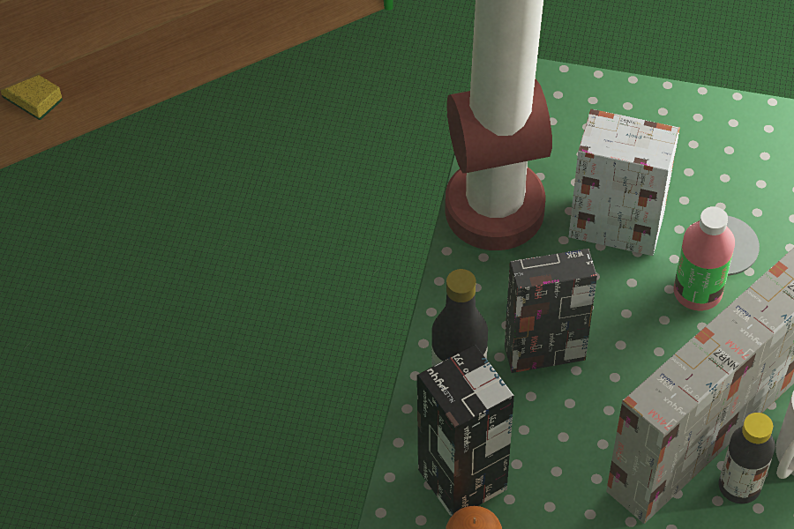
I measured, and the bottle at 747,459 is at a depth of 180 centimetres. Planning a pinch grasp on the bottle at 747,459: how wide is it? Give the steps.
Depth = 180.0 cm (your figure)
Edge pixels: (727, 451), (769, 464)
Apparent size = √((769 - 727)² + (464 - 451)²) = 44 px
Focal length ≈ 1780 px
Physical size = depth · apparent size / focal length = 180.0 · 44 / 1780 = 4.4 cm
